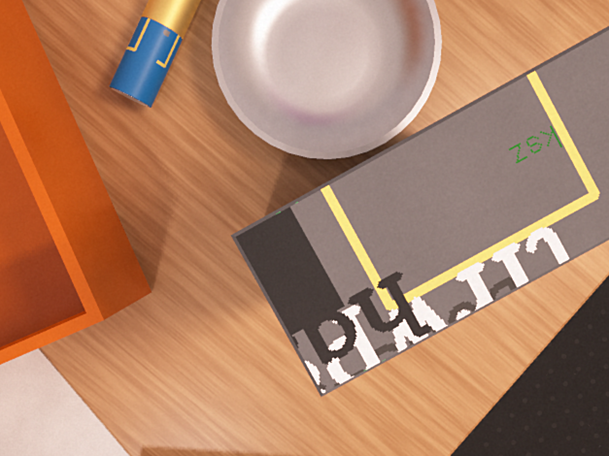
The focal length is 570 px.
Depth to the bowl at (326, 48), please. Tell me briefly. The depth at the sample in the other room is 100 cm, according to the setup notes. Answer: I'd estimate 27.8 cm.
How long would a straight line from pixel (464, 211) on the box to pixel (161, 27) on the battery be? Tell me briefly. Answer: Looks like 18.9 cm.
